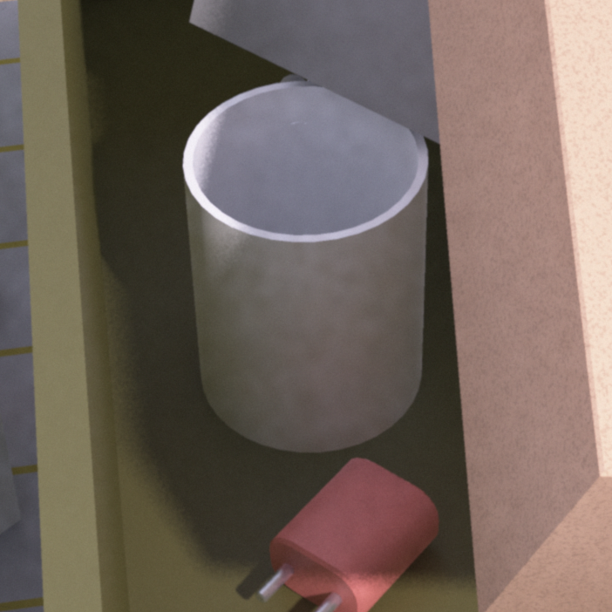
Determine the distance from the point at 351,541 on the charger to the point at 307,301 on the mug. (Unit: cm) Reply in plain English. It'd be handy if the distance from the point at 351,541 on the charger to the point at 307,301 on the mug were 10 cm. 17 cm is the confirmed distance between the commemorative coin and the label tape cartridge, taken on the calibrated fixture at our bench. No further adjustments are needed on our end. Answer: The distance is about 7.7 cm.
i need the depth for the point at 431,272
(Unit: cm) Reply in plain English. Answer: It's roughly 74.1 cm from the lens.
